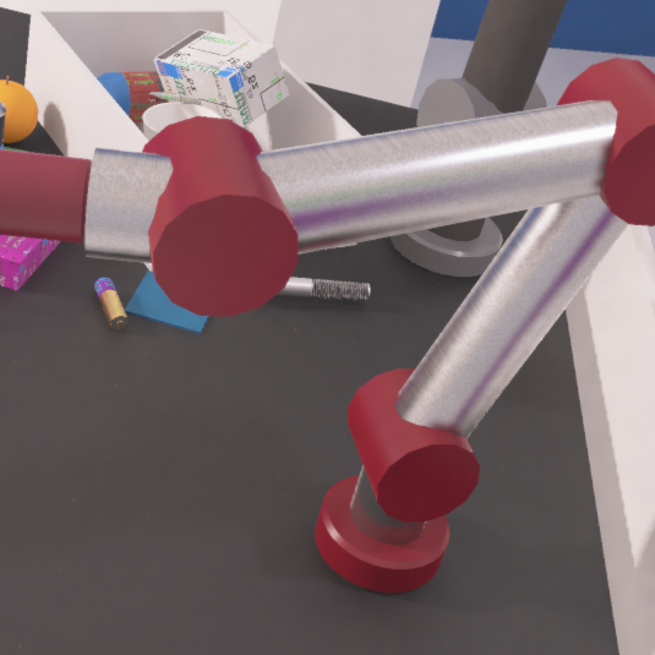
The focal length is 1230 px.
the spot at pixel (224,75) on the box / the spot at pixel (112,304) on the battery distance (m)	0.311
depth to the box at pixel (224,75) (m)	1.352
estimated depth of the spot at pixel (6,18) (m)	1.713
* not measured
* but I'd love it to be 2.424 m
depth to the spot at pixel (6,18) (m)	1.713
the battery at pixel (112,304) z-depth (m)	1.199
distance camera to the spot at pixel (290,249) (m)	0.695
